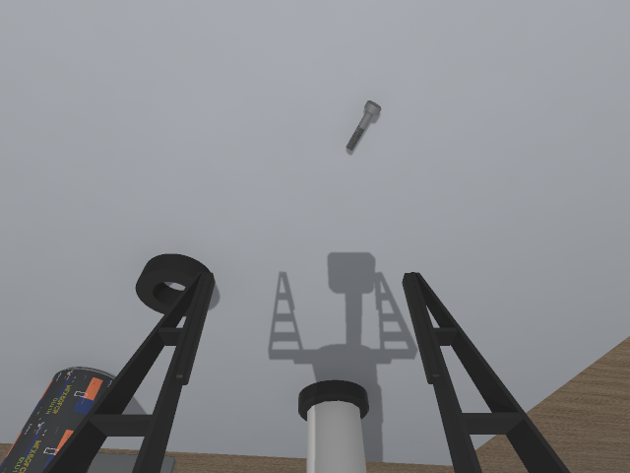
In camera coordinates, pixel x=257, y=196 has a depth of 24.2 centimeters.
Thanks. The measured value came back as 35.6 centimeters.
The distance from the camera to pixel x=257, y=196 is 35.6 centimeters.
